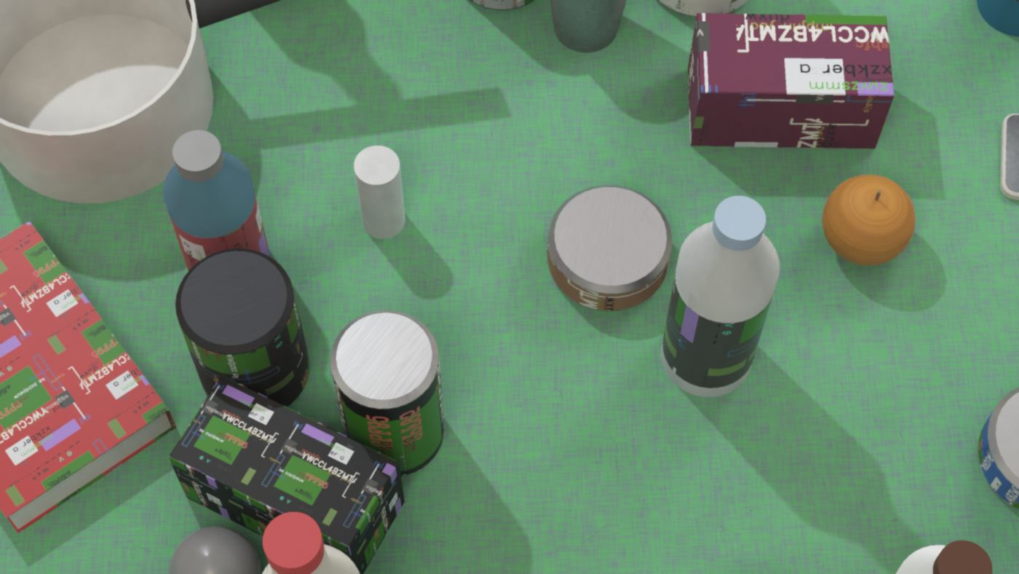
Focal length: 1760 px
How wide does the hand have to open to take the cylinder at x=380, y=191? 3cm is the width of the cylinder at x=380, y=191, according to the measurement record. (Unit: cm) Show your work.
True size = 3.0 cm, as given
So the width is 3.0 cm.
